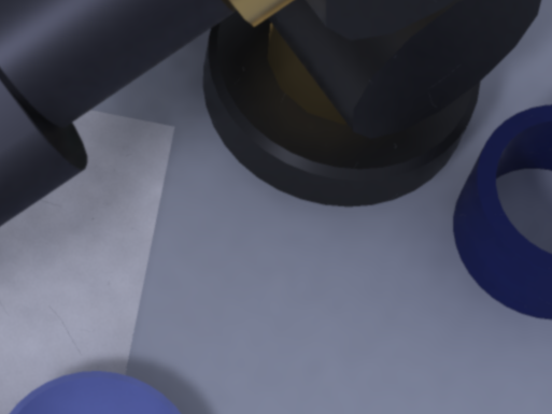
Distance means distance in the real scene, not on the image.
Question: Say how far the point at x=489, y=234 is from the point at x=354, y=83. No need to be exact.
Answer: Approx. 0.11 metres

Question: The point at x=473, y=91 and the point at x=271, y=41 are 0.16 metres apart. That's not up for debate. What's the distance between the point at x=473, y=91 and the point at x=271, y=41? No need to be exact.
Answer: 0.16 metres

